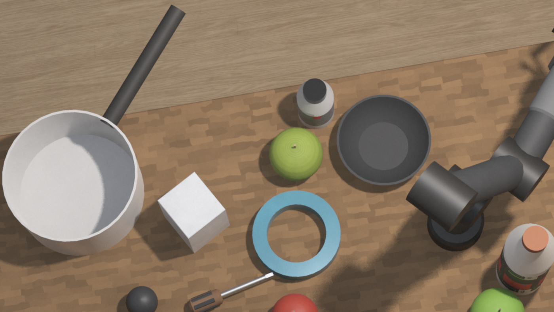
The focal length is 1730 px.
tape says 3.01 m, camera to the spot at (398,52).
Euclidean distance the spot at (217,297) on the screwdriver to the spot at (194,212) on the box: 0.12 m
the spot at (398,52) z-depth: 3.01 m
